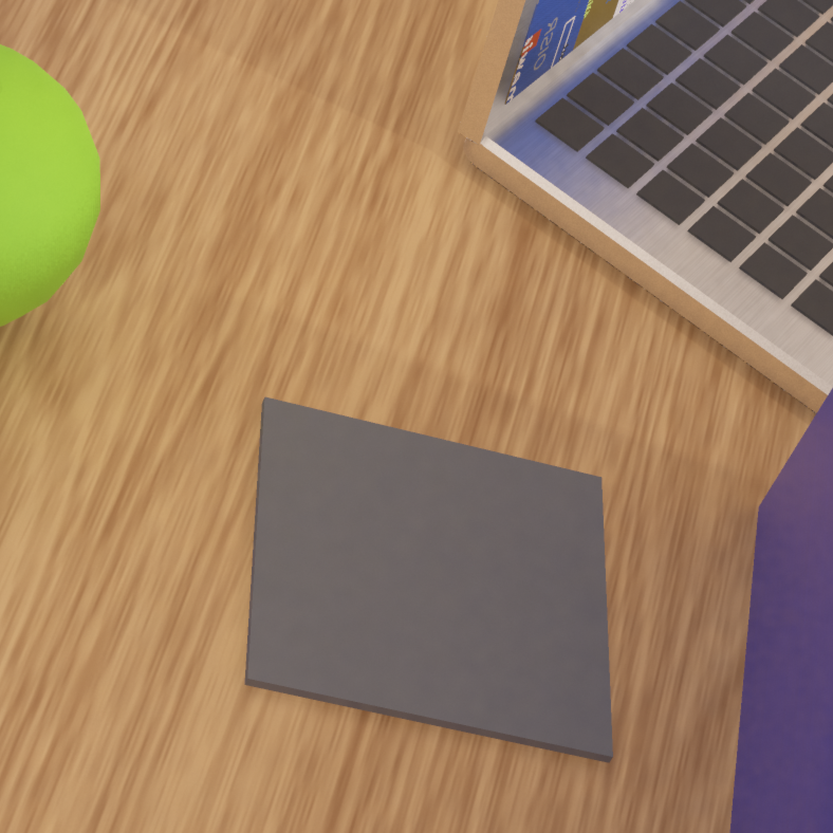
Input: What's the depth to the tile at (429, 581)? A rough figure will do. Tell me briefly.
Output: The z-distance from the camera to the tile at (429, 581) is 0.82 meters.
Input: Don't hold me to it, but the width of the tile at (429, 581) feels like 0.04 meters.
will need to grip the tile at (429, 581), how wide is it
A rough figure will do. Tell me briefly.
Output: The tile at (429, 581) measures 0.1 meters across.
